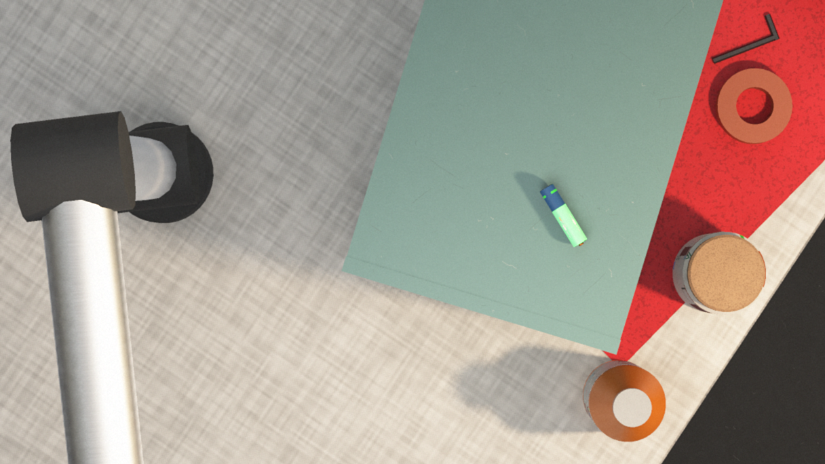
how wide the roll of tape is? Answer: Close to 0.06 m.
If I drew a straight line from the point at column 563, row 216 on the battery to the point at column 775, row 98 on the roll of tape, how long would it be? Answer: It's about 0.52 m.
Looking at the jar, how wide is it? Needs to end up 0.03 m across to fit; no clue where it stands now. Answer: I'd say 0.07 m.
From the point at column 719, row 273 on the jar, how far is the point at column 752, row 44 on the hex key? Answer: approx 0.24 m
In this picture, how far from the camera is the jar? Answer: Around 2.05 m.
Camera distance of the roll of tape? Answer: I'd say 2.17 m.
